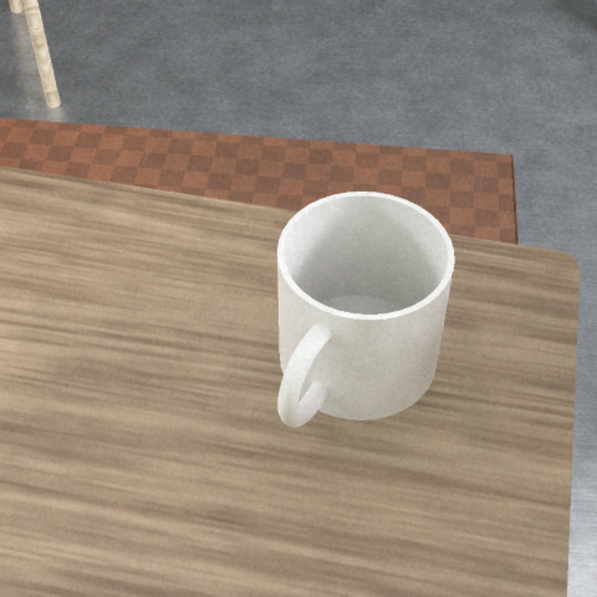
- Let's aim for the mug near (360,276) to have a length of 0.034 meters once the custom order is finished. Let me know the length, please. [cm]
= 11.6
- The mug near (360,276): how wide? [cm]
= 8.1
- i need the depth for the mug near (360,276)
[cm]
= 55
